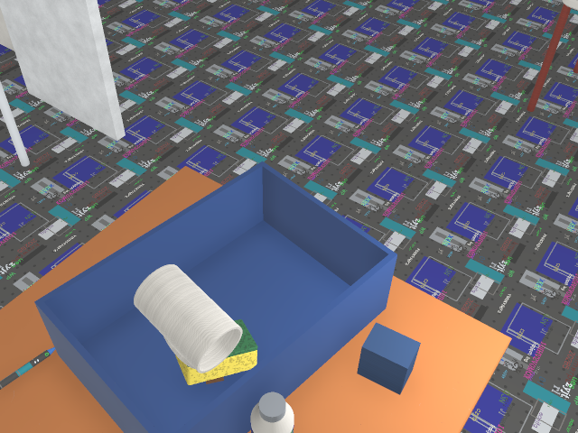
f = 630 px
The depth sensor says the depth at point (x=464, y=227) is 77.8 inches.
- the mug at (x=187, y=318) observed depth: 27 inches
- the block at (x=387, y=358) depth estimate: 30.8 inches
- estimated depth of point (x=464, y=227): 77.8 inches
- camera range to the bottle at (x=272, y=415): 27.1 inches
